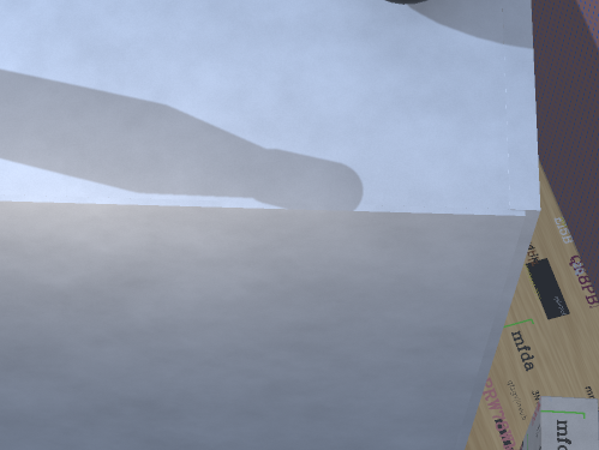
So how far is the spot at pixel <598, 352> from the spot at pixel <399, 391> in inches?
The straight-line distance between the spot at pixel <598, 352> and the spot at pixel <399, 391> is 12.3 in.
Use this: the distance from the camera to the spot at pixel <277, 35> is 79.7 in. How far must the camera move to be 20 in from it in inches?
That comes to 59.7 in.
